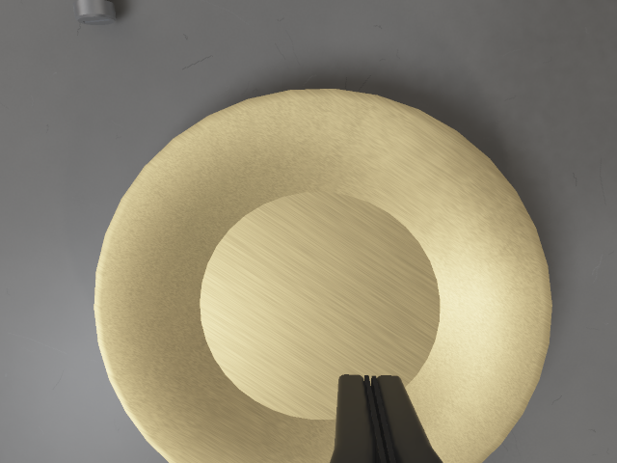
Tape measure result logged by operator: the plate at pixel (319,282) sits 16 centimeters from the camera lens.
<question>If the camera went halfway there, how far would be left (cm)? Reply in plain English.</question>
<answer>Going by the figure you gave, it's 8 centimeters.</answer>
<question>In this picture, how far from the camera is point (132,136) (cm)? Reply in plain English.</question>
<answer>15.7 centimeters from the camera.</answer>
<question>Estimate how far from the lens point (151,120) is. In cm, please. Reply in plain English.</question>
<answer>15.5 centimeters from the camera.</answer>
